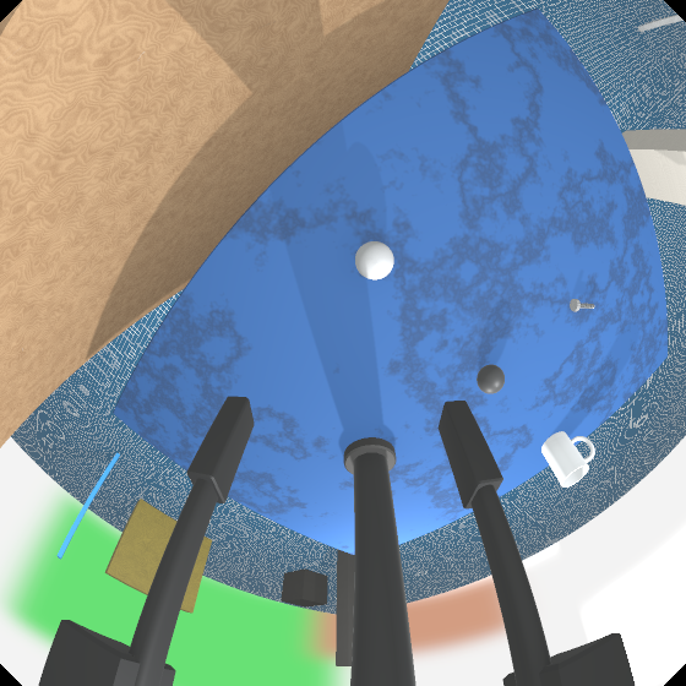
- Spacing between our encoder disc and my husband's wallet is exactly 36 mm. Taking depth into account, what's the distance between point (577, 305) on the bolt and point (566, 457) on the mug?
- The Euclidean distance from point (577, 305) on the bolt to point (566, 457) on the mug measures 307 mm.
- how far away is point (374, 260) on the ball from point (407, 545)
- The straight-line distance between point (374, 260) on the ball and point (407, 545) is 2730 mm.
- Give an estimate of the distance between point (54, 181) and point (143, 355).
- In the real scene, point (54, 181) and point (143, 355) are separated by 319 mm, point to point.
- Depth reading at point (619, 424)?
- Measured from the camera, point (619, 424) is 1548 mm away.
